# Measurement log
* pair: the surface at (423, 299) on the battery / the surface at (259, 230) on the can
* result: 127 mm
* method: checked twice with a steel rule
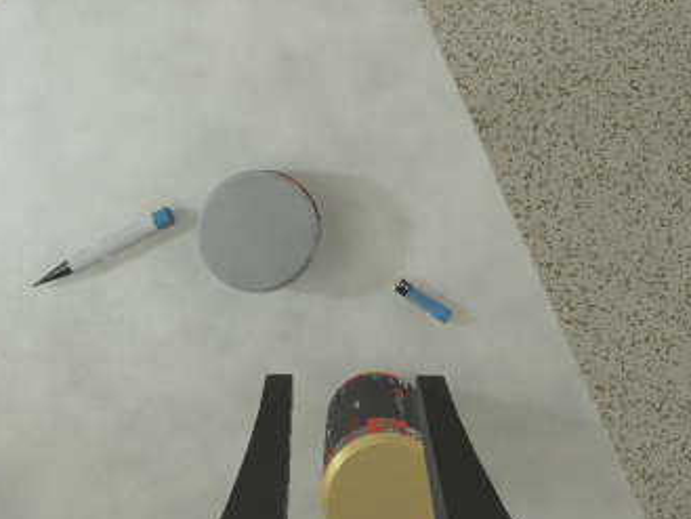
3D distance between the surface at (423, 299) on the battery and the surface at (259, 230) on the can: 127 mm
